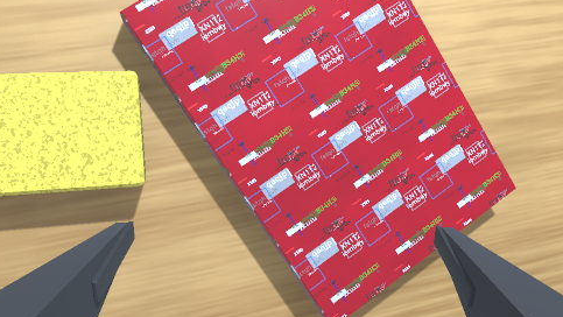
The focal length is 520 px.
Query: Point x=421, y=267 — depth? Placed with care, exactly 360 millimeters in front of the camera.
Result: The stated value is 360 millimeters.
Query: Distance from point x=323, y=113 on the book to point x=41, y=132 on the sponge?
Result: It comes to 156 millimeters.
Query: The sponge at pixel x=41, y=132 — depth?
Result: Depth: 275 millimeters.
